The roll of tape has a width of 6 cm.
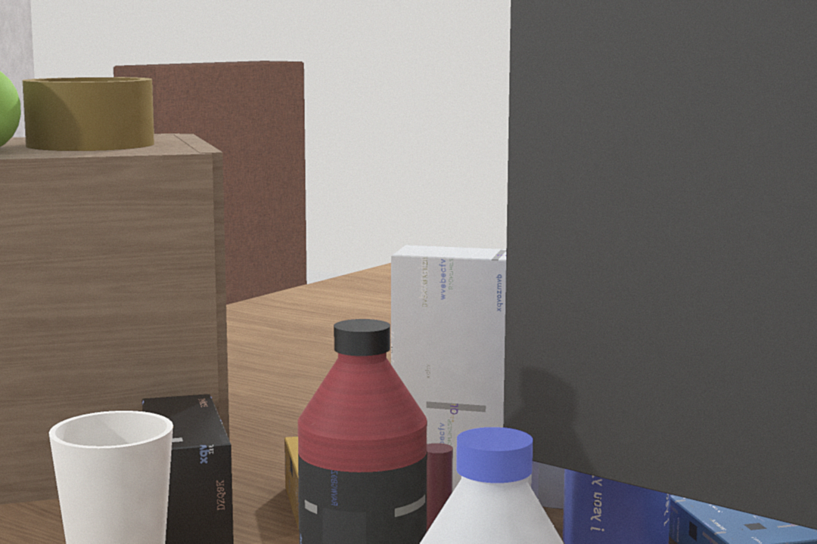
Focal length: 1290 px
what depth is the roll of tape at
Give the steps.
Physical size = 6.0 cm (given)
Edges: (88, 77), (88, 150)
Size in pixels = 150 − 77 = 73 px
Distance from the camera = focal length × physical size ÷ size in pixels = 1290 × 6.0 ÷ 73 = 106.0 cm
